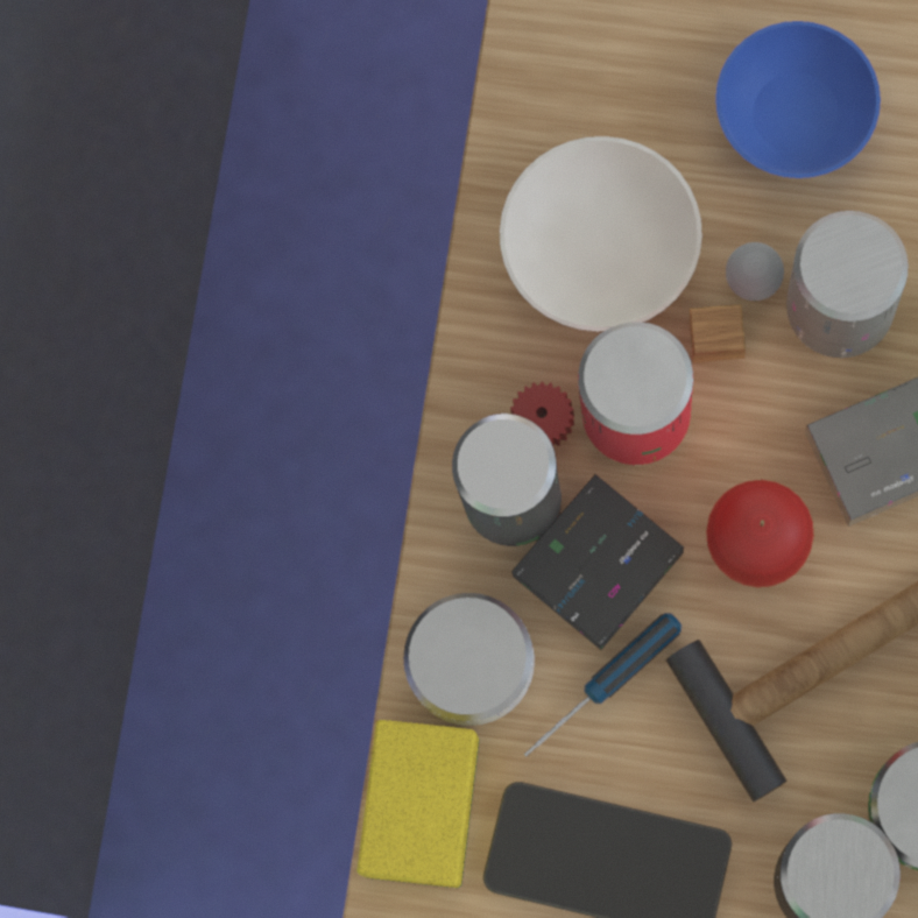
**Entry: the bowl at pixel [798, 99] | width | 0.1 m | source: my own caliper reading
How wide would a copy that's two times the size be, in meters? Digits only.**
0.2

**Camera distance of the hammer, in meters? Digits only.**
1.64

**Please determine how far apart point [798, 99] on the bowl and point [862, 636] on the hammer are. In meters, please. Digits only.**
0.34

